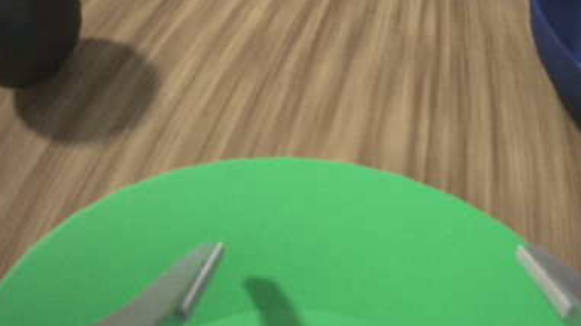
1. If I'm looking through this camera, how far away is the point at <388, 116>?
180 millimeters.
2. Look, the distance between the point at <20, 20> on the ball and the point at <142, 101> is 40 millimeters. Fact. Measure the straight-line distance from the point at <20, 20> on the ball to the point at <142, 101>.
40 millimeters.
